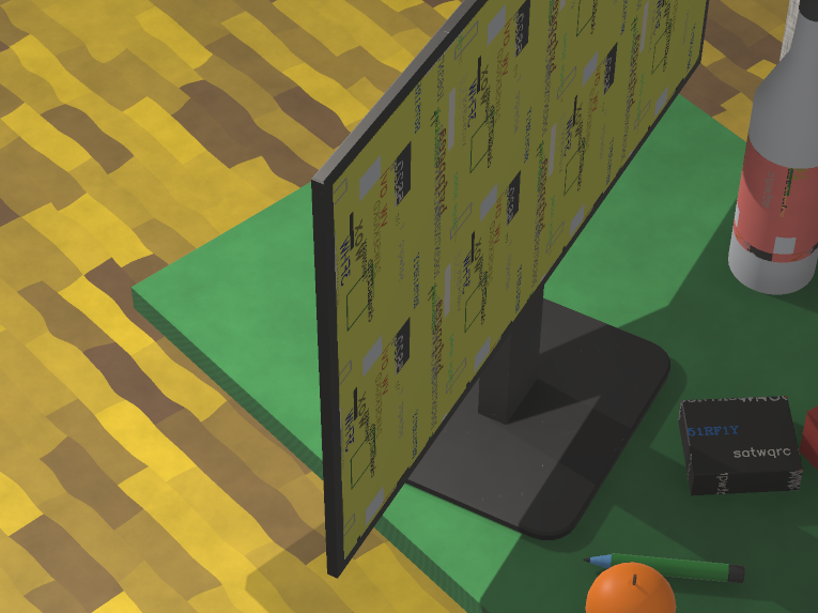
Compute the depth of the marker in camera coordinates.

roughly 1.64 m

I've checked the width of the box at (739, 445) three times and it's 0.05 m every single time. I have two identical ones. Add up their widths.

0.1 m

